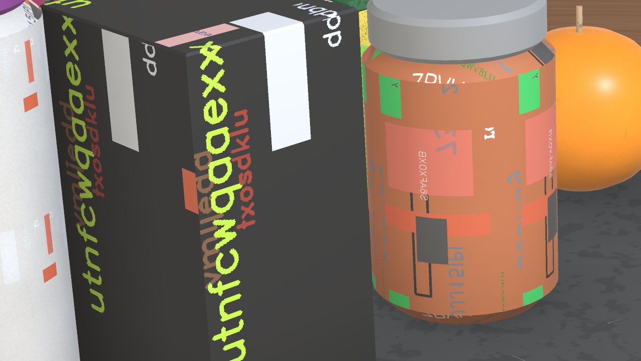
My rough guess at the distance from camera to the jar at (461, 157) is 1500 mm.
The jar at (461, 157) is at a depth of 640 mm.
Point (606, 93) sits 742 mm from the camera.
